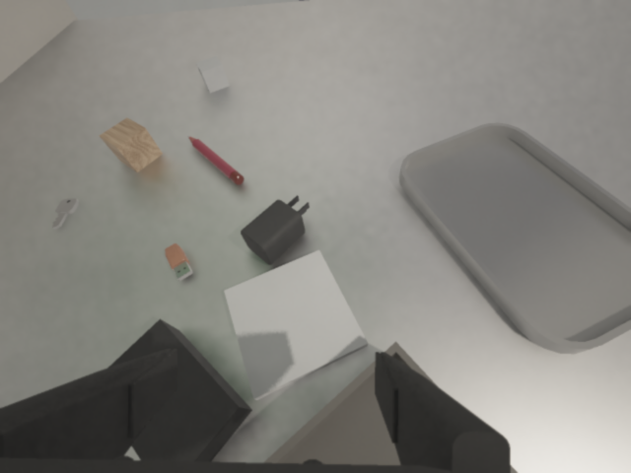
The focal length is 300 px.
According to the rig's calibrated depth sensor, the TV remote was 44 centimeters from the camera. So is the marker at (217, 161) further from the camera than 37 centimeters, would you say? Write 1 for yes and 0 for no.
0
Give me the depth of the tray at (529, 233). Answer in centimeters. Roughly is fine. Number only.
24
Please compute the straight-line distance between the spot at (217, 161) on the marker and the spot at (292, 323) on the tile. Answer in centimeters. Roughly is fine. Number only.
19
